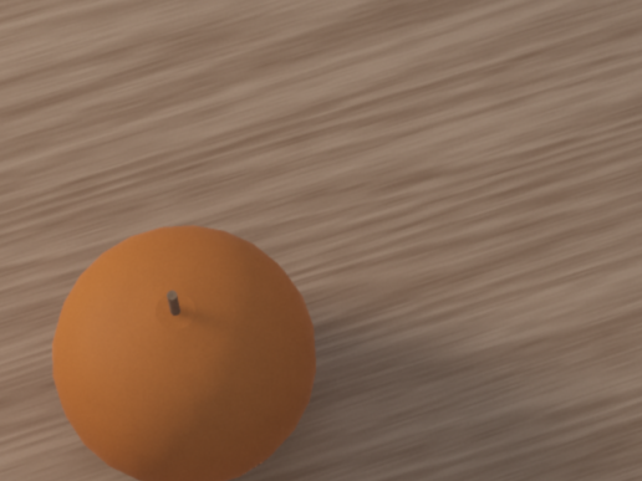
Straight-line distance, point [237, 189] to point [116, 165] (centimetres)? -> It's about 4 centimetres.
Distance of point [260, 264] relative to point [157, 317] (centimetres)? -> About 3 centimetres, straight-line.
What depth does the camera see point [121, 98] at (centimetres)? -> About 59 centimetres from the camera.
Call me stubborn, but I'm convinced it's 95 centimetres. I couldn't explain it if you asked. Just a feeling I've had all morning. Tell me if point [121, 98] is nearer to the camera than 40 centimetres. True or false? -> false
